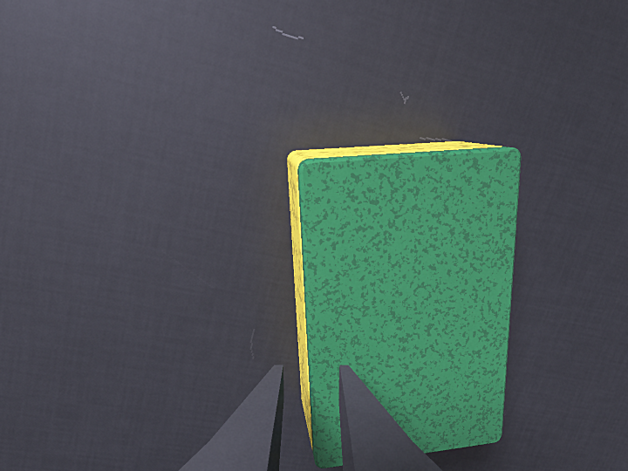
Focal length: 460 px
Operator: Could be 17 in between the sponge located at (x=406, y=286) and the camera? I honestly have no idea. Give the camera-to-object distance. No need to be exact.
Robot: 6 in
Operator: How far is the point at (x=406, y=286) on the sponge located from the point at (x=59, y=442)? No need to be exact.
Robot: 6 in
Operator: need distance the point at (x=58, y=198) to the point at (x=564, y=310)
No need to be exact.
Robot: 8 in
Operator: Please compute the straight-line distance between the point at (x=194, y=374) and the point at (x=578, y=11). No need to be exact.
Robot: 8 in
